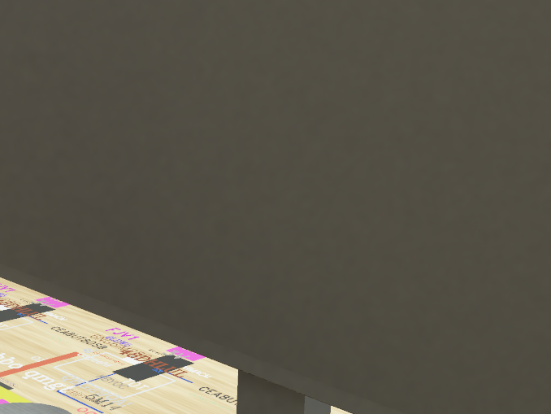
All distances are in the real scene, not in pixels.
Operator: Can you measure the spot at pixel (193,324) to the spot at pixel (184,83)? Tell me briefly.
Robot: ~15 centimeters
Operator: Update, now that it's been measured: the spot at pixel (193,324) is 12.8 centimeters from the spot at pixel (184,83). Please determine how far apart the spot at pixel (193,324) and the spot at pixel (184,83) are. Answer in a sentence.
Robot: You said it's 12.8 centimeters.
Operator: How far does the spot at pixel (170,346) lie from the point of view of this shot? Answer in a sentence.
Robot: It's 86.7 centimeters away.
